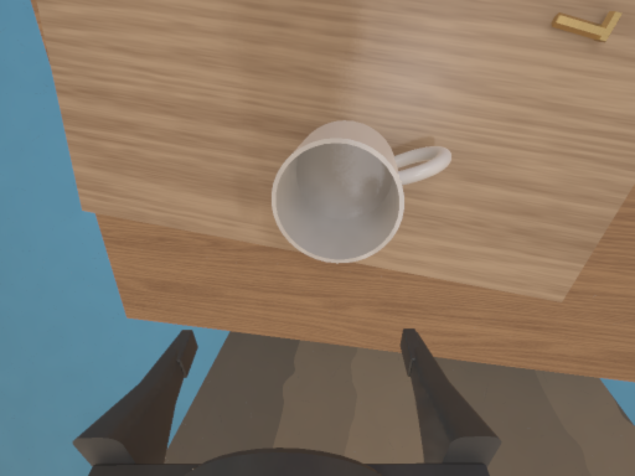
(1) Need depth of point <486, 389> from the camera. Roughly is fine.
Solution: About 0.69 m
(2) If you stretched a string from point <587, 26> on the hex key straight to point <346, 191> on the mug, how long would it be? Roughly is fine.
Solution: About 0.19 m
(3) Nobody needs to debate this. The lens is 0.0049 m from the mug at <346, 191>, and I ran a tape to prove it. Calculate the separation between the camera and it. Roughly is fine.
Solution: About 0.29 m, going by the photo. Is 0.0049 m a typo?
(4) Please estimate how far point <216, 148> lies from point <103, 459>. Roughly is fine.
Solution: About 0.25 m
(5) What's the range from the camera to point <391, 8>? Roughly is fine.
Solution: About 0.23 m
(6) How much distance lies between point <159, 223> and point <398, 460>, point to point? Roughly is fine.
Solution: About 0.54 m
